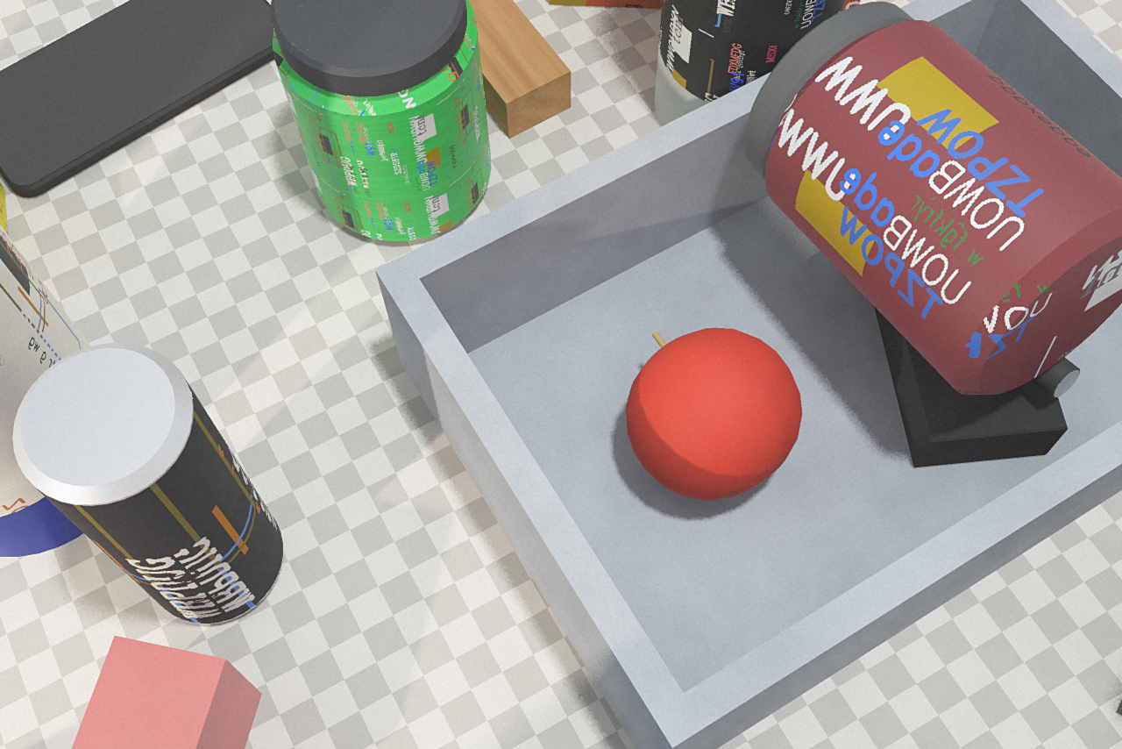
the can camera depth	36 centimetres
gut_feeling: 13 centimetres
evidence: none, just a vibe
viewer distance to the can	36 centimetres
